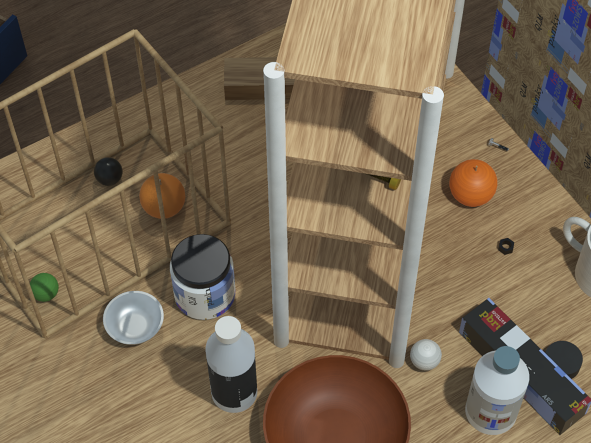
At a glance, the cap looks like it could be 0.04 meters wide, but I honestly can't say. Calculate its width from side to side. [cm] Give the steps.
Distance from the camera ≈ 168.0 cm
Opposite edges: (553, 342), (580, 368)
Size in the image = √((580 − 553)² + (368 − 342)²) = 37 px
Focal length ≈ 1320 px
Real size = distance from the camera × size in the image ÷ focal length = 168.0 × 37 ÷ 1320 = 4.7 cm
